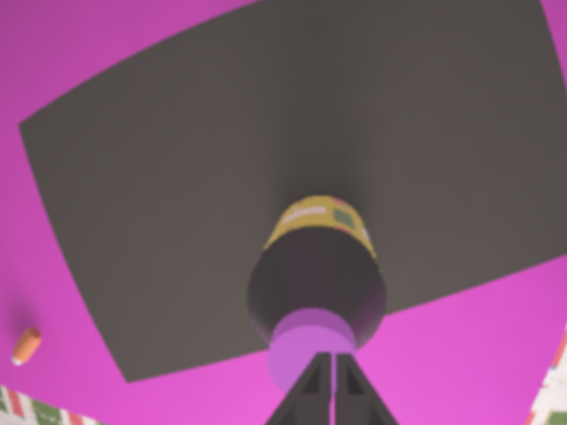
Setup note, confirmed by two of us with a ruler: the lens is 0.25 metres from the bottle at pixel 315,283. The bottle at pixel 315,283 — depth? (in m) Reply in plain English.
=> Using the given value, 0.25 metres.
